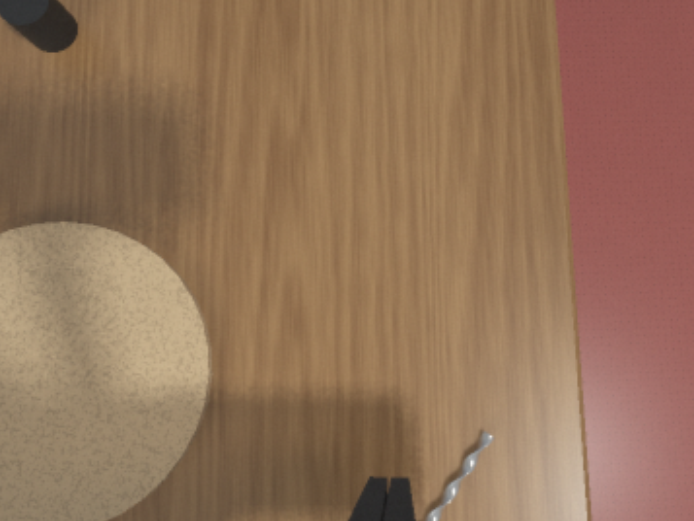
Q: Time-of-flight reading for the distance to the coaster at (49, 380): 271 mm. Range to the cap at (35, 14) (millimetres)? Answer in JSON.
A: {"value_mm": 275}
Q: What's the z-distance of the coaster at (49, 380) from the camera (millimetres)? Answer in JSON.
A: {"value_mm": 271}
